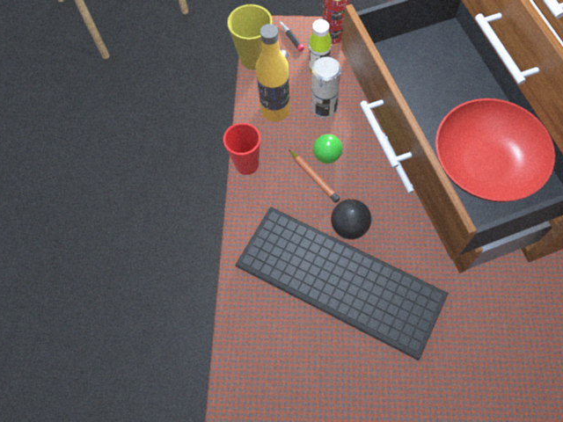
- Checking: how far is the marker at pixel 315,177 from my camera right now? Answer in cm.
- About 108.4cm.
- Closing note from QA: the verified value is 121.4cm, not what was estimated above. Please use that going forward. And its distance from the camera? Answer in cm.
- 121.4cm.
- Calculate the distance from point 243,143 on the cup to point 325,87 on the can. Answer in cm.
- About 21cm.
